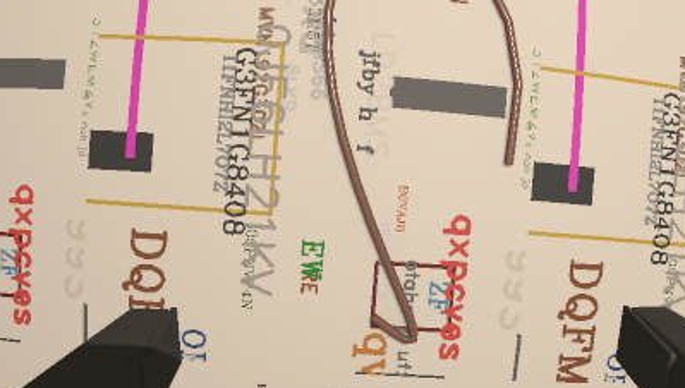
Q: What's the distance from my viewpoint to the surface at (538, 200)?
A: about 14.6 inches
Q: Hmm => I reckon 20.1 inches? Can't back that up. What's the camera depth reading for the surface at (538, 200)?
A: about 14.6 inches
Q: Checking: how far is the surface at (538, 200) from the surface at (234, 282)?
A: about 6.7 inches
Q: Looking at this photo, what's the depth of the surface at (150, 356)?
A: about 3.8 inches
